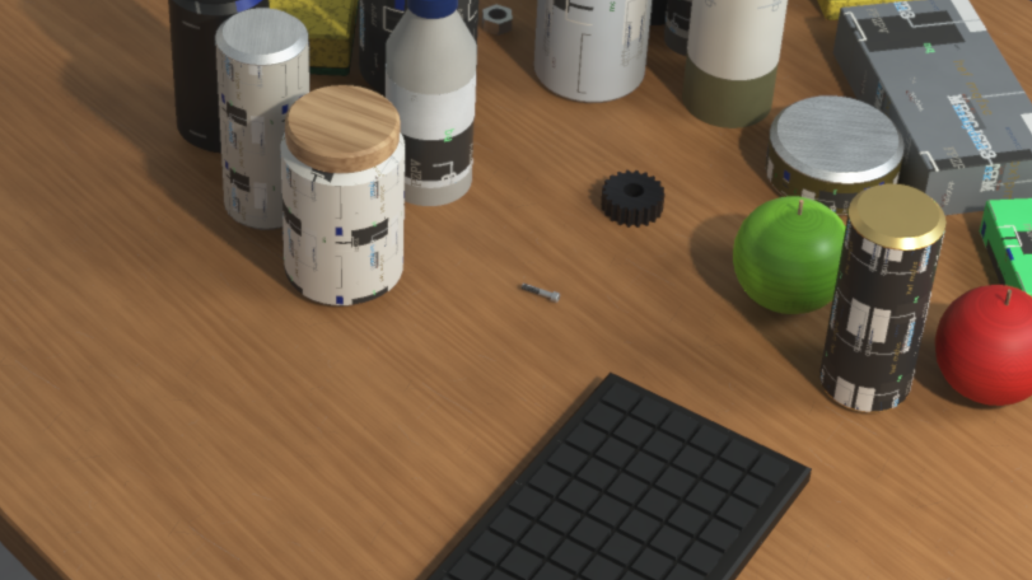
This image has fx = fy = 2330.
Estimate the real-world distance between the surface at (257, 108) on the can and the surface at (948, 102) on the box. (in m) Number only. 0.45
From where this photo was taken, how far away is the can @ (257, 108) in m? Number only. 1.35
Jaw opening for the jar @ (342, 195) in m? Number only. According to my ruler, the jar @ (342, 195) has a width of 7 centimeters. 0.07
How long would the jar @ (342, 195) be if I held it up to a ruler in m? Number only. 0.13
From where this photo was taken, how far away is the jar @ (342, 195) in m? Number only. 1.34
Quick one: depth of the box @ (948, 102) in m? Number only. 1.53
